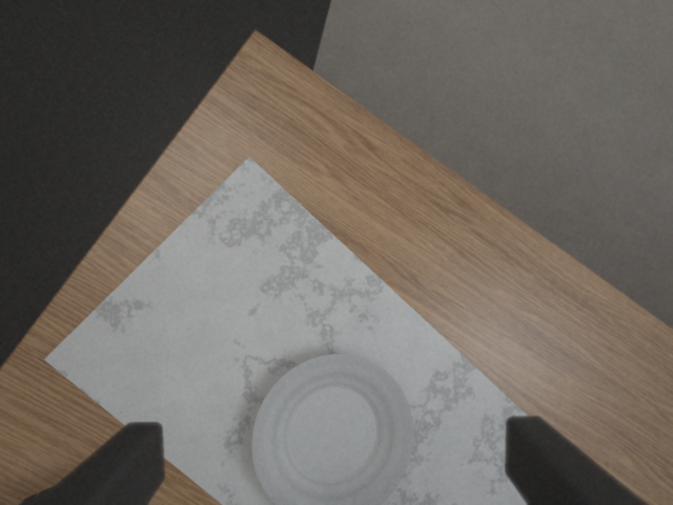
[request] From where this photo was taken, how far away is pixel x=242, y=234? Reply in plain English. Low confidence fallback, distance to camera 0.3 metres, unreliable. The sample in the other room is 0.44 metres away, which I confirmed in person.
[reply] 0.36 metres or so.
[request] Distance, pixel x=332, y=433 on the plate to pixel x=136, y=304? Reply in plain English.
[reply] Straight line: 0.21 metres.
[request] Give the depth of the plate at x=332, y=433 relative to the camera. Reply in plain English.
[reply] That's 0.36 metres.
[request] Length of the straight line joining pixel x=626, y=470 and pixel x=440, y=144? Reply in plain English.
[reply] I'd say 0.6 metres.
